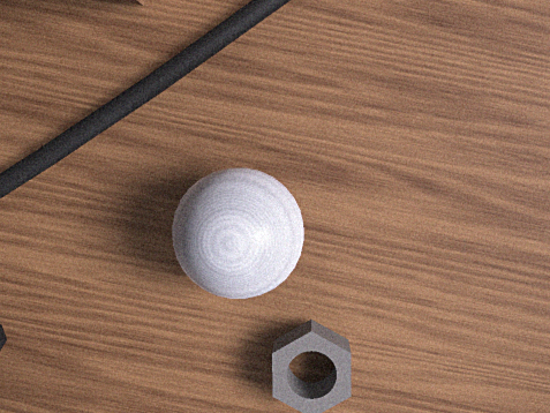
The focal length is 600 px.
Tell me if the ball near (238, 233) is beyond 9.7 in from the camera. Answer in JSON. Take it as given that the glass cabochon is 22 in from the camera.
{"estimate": false}
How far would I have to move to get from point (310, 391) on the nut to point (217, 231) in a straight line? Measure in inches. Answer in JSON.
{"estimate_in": 2.8}
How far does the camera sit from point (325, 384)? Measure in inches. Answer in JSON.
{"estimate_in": 7.9}
